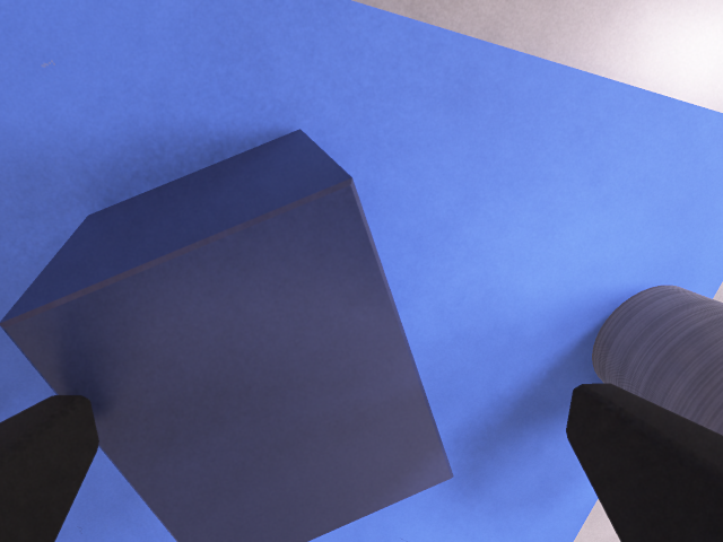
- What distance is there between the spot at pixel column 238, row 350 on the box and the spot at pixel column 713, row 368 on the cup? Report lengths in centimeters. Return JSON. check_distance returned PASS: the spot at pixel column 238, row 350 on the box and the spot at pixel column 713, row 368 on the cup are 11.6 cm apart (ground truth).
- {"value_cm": 11.6}
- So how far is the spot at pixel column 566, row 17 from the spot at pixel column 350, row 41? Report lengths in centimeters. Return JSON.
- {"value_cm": 5.2}
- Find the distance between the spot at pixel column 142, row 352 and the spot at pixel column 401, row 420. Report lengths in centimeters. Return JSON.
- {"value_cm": 4.4}
